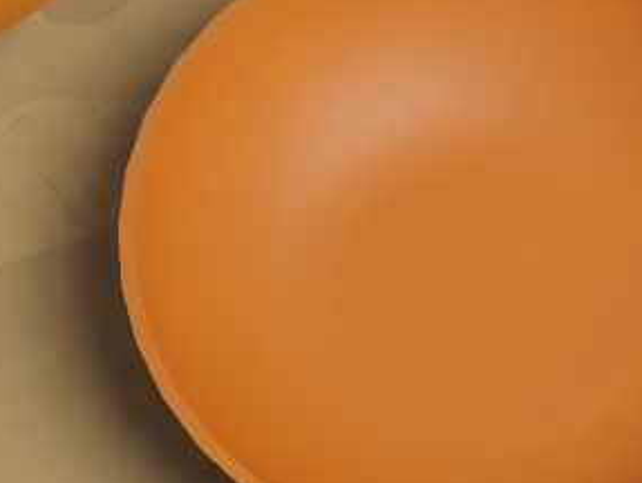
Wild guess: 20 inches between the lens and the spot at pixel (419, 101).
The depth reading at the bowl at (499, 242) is 45.2 inches.
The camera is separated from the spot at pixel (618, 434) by 44.4 inches.
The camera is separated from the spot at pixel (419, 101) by 45.6 inches.
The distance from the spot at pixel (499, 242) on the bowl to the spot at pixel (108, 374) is 3.1 inches.
